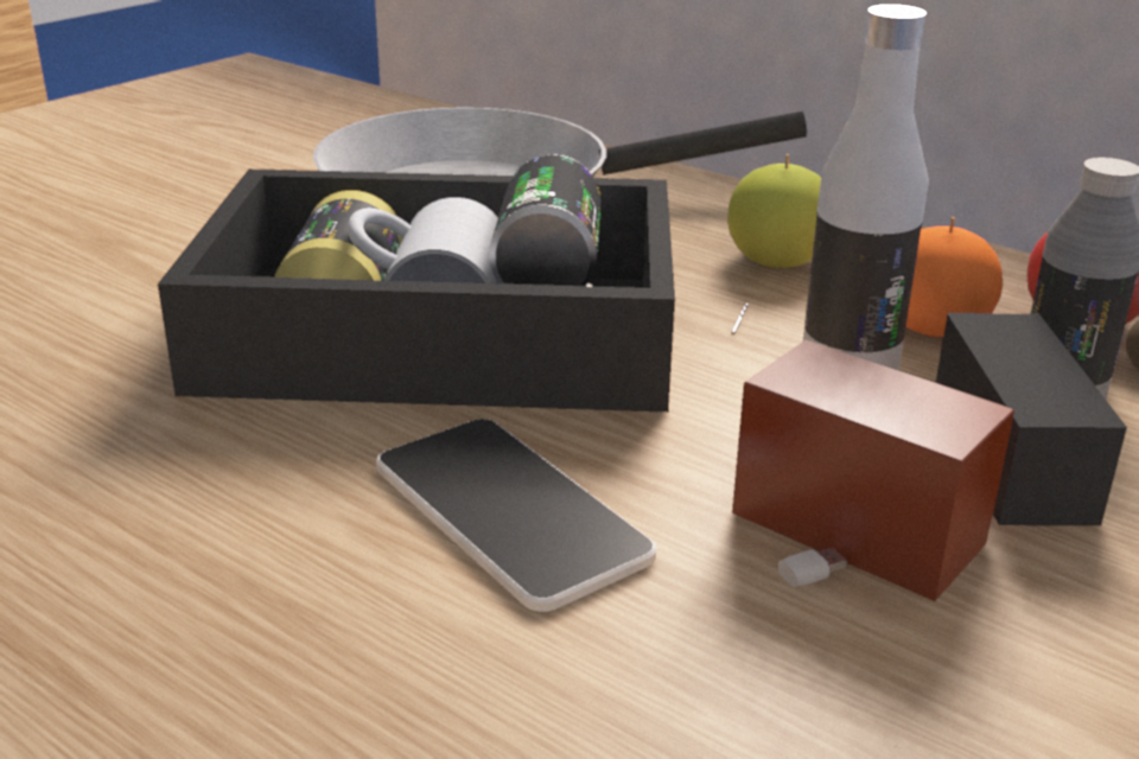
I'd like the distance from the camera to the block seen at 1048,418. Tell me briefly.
About 63.9 cm.
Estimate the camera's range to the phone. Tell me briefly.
Roughly 64.9 cm from the viewpoint.
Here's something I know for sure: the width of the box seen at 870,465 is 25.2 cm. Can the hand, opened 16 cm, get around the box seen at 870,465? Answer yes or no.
no
